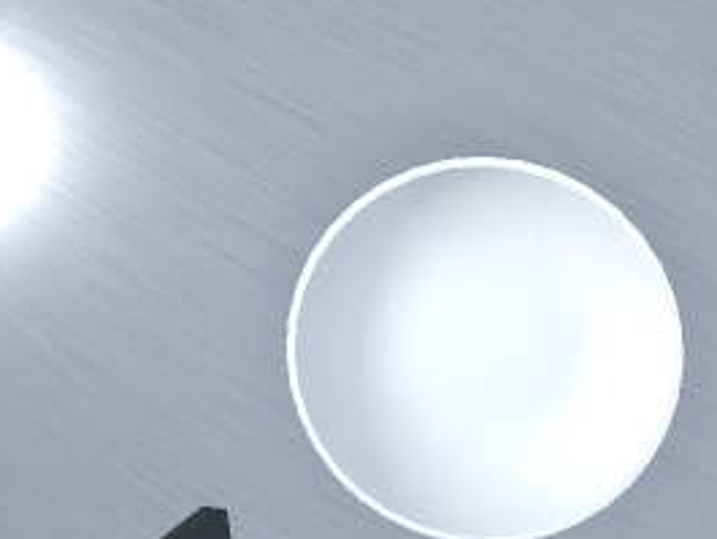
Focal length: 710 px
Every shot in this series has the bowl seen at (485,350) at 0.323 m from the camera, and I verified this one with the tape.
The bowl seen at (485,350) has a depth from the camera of 0.323 m.
